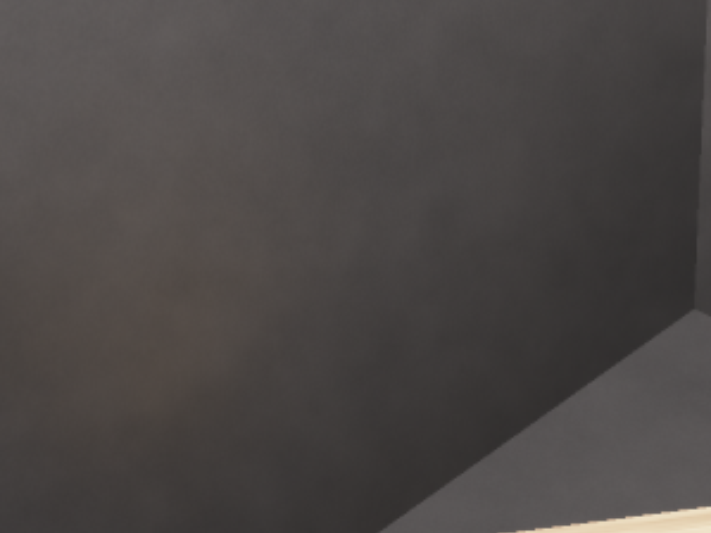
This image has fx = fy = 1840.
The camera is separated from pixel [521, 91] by 39.7cm.
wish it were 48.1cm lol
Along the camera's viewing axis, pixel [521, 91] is 39.7cm out.
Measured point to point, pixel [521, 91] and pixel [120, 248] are 10.6cm apart.
